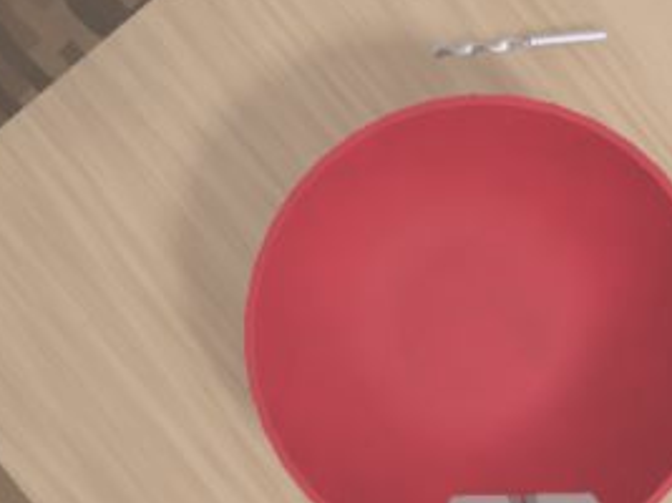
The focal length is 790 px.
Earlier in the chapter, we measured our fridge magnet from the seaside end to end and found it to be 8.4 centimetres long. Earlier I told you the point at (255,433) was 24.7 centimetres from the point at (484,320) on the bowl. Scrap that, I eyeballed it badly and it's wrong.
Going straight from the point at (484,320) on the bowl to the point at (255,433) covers 8.8 centimetres.
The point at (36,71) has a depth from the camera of 113.4 centimetres.
